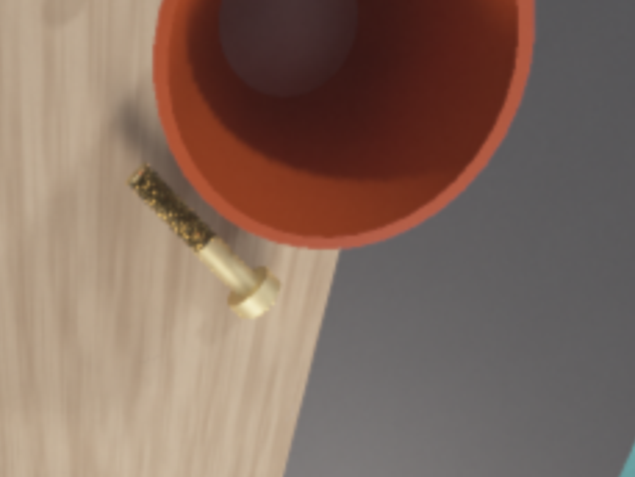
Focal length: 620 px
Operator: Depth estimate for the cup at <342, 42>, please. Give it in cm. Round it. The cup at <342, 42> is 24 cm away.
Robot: Using the given value, 24 cm.
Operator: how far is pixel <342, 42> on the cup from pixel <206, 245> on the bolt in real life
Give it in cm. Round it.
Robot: 9 cm
